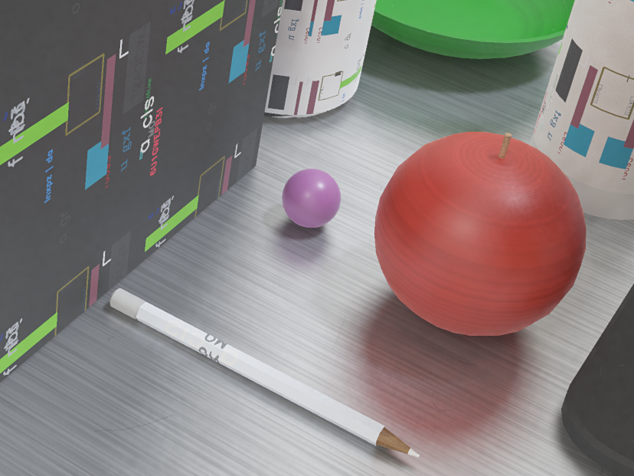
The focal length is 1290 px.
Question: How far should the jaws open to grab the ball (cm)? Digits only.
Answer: 2.5

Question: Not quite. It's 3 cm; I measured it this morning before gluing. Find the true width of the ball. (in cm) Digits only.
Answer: 3

